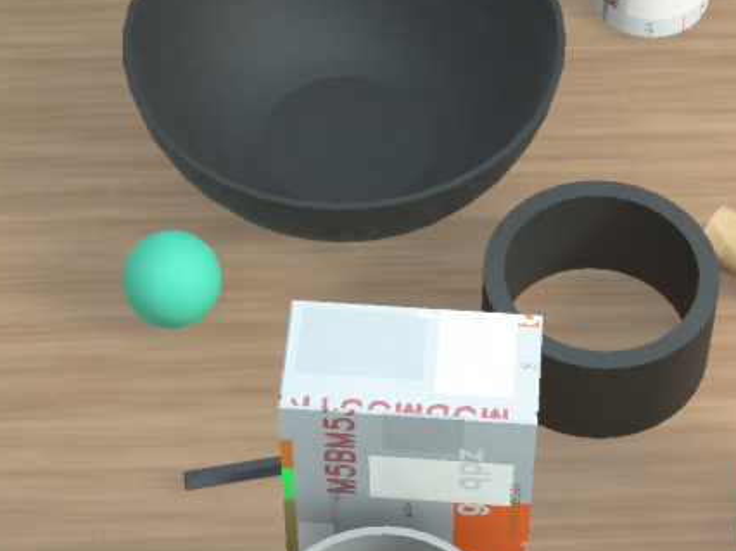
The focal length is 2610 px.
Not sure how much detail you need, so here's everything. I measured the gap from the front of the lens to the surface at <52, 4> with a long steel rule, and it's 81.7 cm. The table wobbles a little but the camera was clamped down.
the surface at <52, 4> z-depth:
81.7 cm
